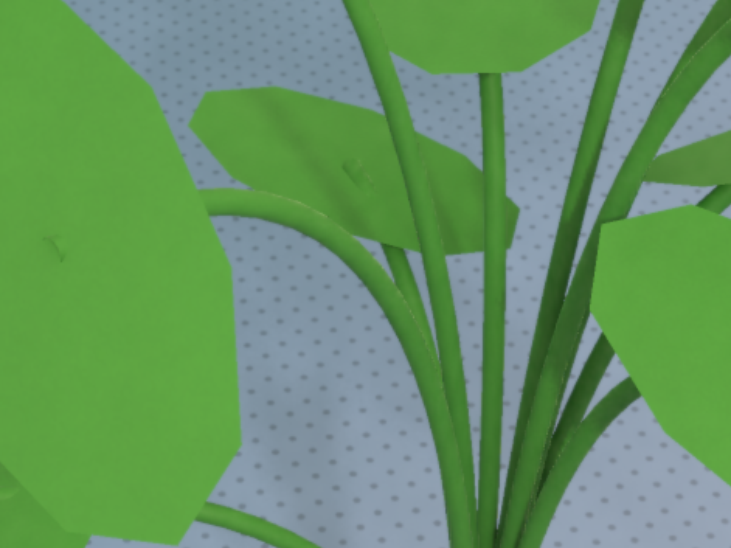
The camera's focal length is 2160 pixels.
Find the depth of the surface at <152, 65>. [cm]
83.8 cm
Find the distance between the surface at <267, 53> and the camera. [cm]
84.7 cm
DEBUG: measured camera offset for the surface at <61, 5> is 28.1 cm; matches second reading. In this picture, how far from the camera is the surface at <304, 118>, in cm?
45.7 cm
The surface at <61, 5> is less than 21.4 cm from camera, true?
no
